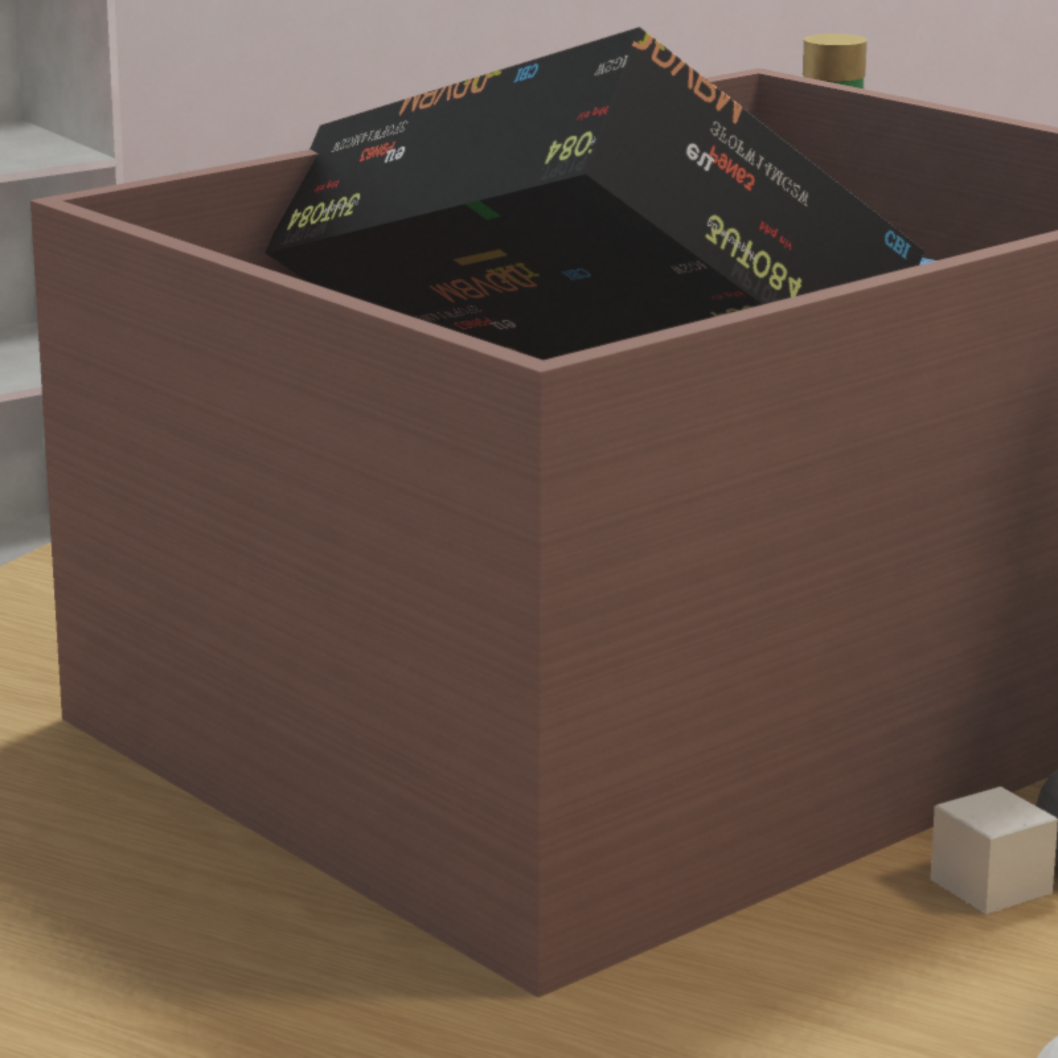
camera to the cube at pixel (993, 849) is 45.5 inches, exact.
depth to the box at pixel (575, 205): 46.4 inches
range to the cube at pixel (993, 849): 45.5 inches
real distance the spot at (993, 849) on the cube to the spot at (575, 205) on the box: 12.7 inches
